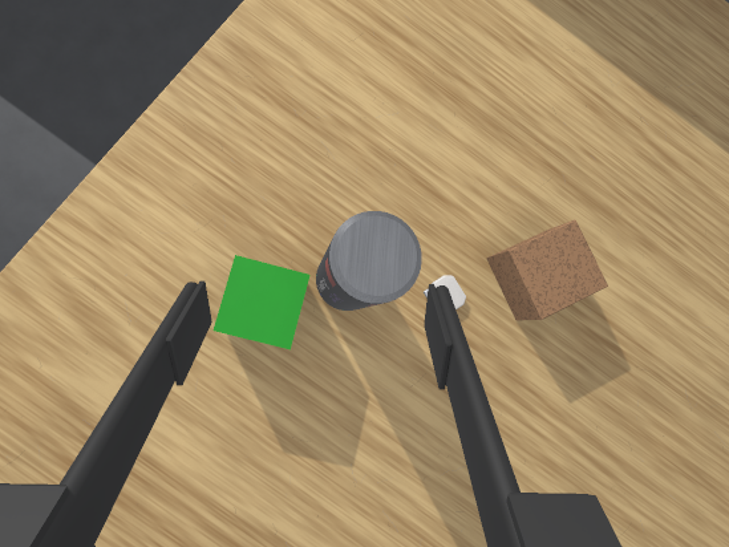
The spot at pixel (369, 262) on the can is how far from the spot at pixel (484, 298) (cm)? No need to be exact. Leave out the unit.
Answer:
18
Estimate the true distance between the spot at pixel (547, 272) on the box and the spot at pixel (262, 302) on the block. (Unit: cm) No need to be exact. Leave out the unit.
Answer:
23
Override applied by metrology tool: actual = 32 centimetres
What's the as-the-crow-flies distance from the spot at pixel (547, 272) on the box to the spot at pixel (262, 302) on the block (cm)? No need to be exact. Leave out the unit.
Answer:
32
